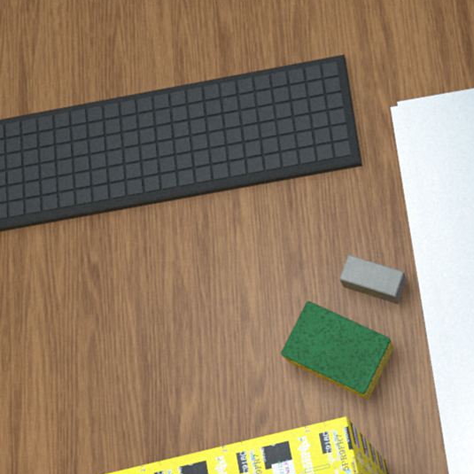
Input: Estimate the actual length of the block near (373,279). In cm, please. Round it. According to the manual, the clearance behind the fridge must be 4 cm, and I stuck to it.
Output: 6 cm.
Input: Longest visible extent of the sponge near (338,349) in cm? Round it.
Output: 10 cm.
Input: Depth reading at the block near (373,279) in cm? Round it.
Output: 112 cm.
